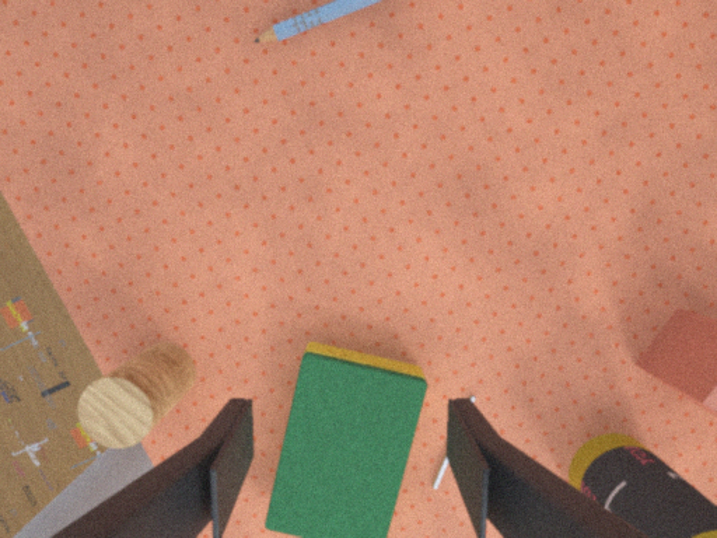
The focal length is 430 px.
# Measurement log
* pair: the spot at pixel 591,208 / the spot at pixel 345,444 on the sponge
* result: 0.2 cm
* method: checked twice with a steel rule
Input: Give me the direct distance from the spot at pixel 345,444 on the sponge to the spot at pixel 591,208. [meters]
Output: I think there's been a mix-up: it looks like 0.199 meters, not 0.2 cm.
